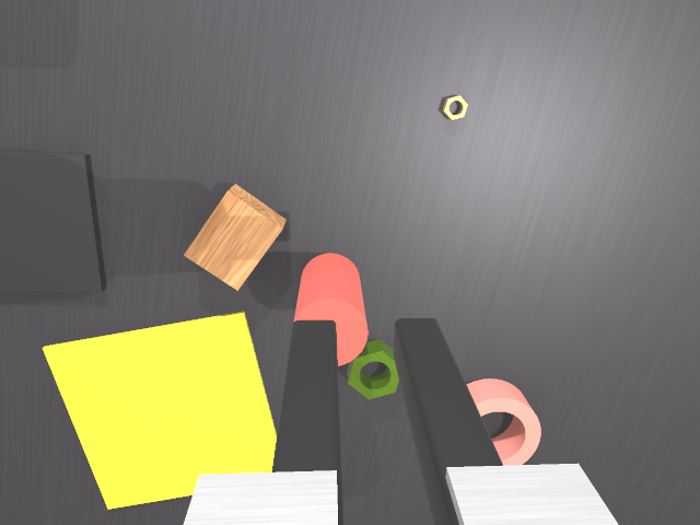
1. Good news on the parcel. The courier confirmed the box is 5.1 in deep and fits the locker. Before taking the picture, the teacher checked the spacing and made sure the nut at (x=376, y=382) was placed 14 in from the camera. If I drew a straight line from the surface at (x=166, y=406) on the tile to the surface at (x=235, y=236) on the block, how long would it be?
Straight line: 5.8 in.
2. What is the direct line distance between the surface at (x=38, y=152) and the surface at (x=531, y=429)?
14.4 in
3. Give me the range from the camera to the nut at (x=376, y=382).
The stated value is 14 in.
